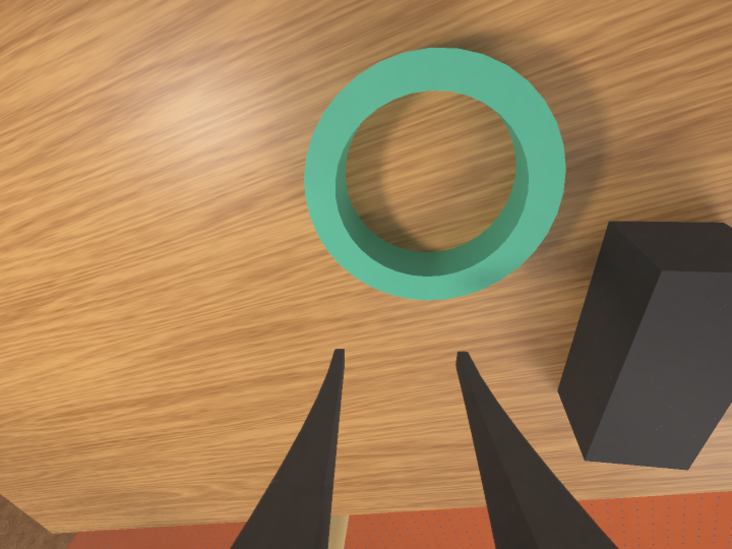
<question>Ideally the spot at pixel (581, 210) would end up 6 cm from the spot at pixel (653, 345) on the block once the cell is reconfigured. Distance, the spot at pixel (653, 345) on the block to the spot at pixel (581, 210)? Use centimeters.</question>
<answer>roughly 6.3 cm</answer>
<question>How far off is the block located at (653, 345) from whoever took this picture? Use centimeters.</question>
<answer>I'd say 15 cm.</answer>
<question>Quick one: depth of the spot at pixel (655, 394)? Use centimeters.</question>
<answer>Looks like 16.3 cm.</answer>
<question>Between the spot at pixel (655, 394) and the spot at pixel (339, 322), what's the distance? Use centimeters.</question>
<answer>Looks like 15.3 cm.</answer>
